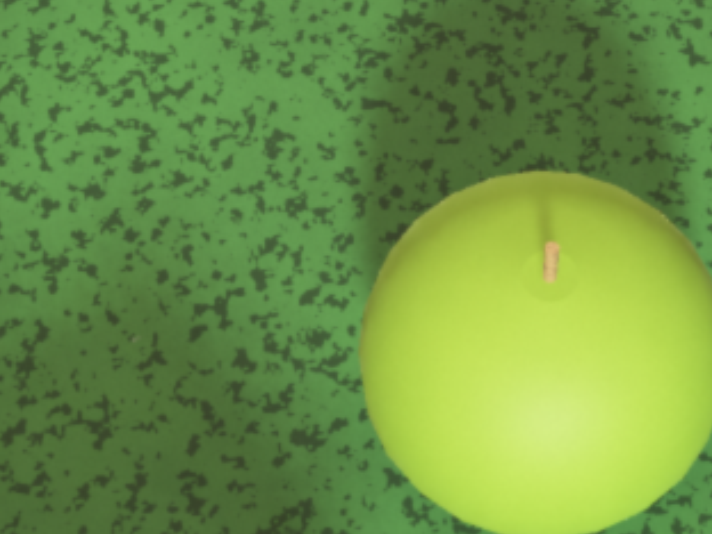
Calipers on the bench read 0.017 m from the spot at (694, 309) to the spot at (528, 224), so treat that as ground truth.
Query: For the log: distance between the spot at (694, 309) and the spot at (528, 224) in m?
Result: The answer is 0.017 m.
